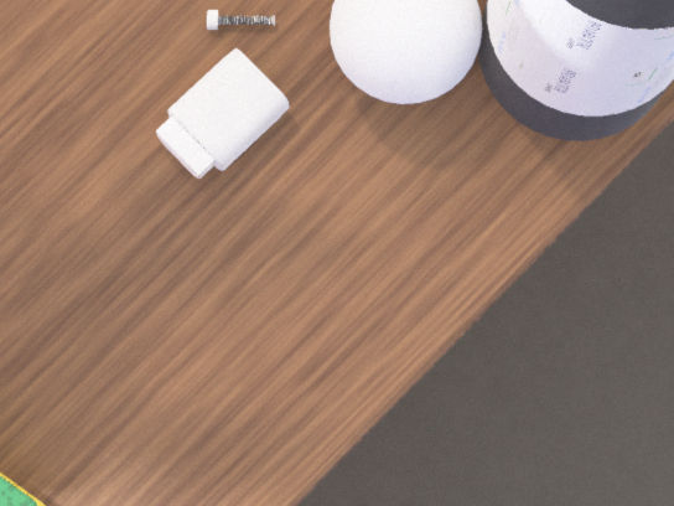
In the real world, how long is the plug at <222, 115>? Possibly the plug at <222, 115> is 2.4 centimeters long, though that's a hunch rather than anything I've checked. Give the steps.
Distance ~ 73.2 cm
Edge pixels: (177, 157), (264, 75)
Apparent span = sqrt((264 - 177)**2 + (157 - 75)**2) = 120 px
Focal length ~ 1940 px
Actual span = distance * apparent span / focal length = 73.2 * 120 / 1940 = 4.5 cm
